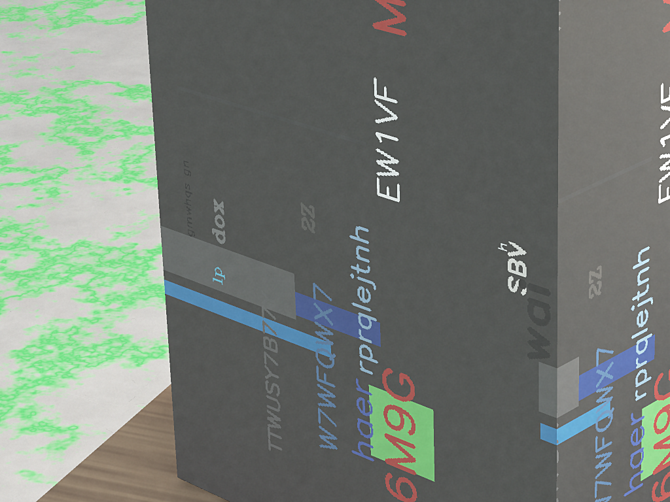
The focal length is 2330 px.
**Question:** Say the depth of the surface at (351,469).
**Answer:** around 73.7 centimetres

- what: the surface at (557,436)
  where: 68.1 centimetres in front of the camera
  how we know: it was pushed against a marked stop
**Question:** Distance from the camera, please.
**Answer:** 68.1 centimetres

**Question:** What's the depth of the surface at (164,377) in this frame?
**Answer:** around 231.6 centimetres

